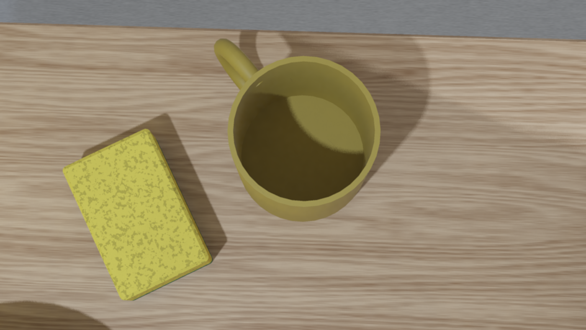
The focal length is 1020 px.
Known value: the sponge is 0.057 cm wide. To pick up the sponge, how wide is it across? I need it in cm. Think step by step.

0.057 cm can't be right, so I'll go by the picture.
Distance from the camera ≈ 60.1 cm
Opposite edges: (92, 236), (182, 194)
Span in pixels = √((182 − 92)² + (236 − 194)²) = 99 px
Physical span = distance from the camera × span in pixels / focal length = 60.1 × 99 / 1020 = 5.8 cm
